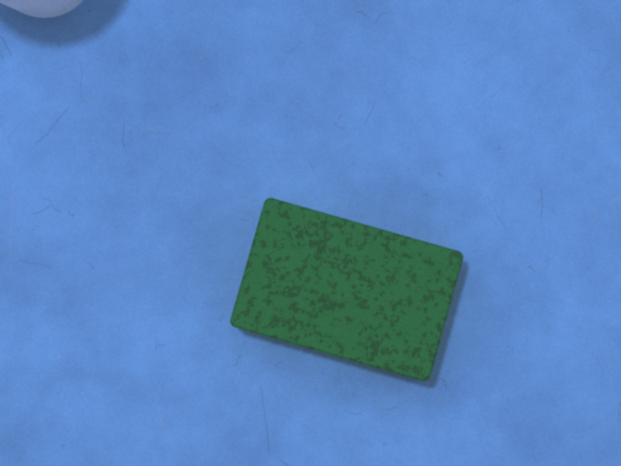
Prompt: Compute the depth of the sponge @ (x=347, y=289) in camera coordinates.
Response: 742 mm

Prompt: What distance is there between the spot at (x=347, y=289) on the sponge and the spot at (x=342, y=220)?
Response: 34 mm

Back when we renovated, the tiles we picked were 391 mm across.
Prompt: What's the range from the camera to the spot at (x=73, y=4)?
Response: 773 mm

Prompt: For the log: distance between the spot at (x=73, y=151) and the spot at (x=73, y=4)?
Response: 76 mm

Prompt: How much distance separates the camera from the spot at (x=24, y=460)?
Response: 770 mm

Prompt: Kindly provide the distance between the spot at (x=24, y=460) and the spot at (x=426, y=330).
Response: 218 mm

